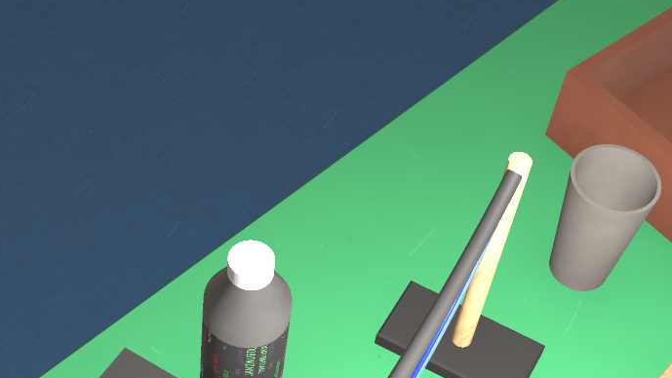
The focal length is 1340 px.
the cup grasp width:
58 mm
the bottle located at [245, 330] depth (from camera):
864 mm
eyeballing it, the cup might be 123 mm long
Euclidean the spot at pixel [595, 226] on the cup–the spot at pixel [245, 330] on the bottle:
275 mm
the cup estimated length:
116 mm
